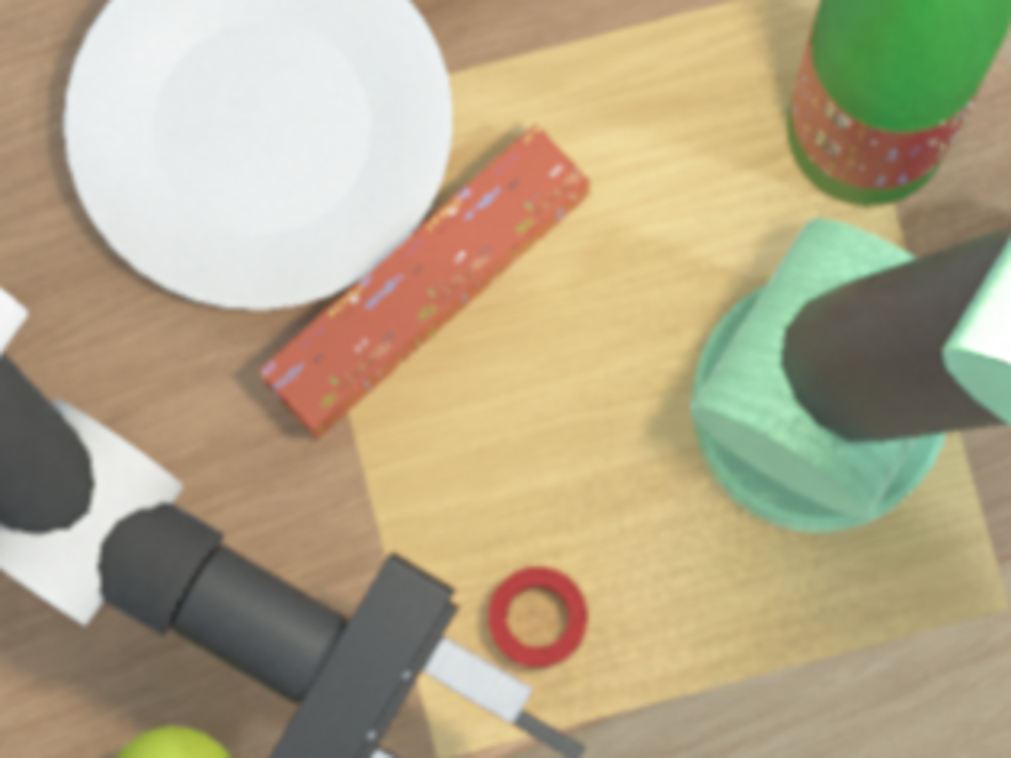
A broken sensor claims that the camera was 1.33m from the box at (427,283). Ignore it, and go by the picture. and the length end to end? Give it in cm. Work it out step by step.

Distance ~ 158.1 cm
Opposite edges: (288, 404), (565, 157)
Apparent size = sqrt((565 - 288)**2 + (404 - 157)**2) = 371 px
Focal length ~ 3040 px
Physical size = distance * apparent size / focal length = 158.1 * 371 / 3040 = 19.3 cm
